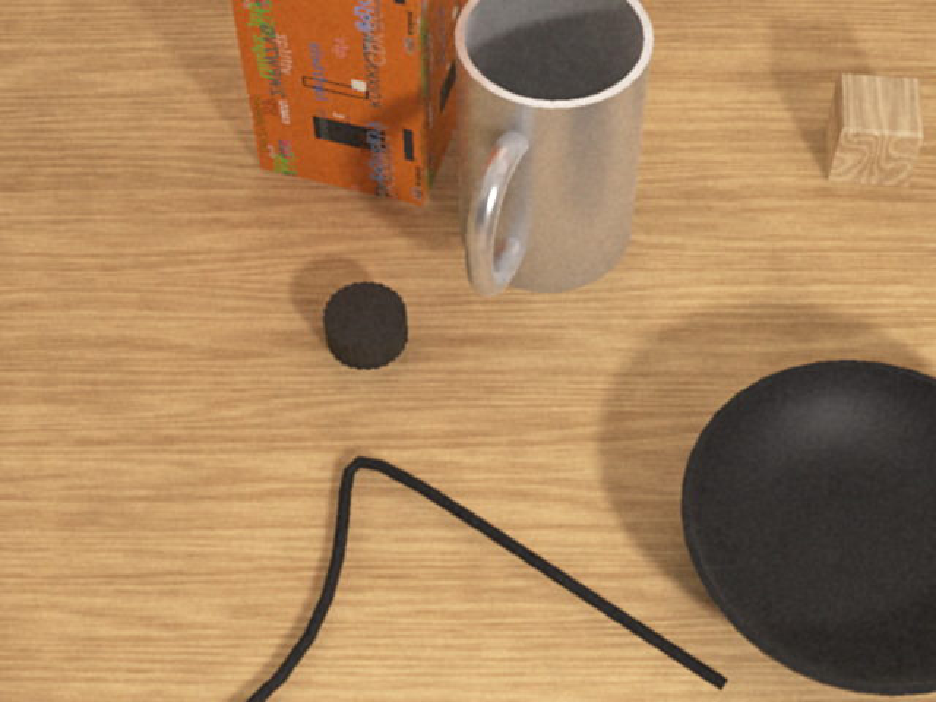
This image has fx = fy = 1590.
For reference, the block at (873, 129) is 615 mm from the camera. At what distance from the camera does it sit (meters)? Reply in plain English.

Using the given value, 0.615 m.

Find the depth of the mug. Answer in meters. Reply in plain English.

Depth: 0.541 m.

